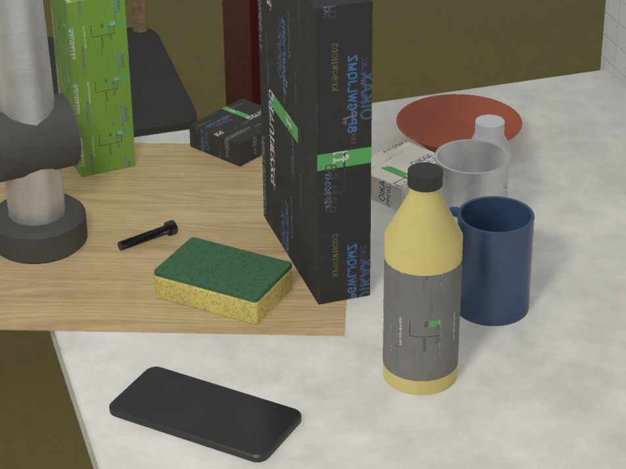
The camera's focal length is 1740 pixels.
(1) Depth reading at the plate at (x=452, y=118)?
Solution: Approx. 2.01 m
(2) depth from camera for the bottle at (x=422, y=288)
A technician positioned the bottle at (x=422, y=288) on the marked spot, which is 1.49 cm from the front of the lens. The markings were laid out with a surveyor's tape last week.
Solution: About 1.49 m, going by the photo. Is 1.49 cm a typo?
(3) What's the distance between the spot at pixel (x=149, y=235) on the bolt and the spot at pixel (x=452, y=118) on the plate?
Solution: Approx. 0.43 m
